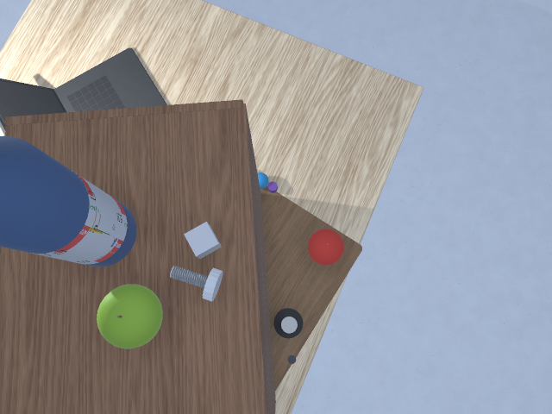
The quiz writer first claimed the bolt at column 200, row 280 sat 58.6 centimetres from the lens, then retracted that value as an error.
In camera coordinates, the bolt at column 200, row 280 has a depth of 57.2 centimetres.
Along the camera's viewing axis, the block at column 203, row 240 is 57.5 centimetres out.
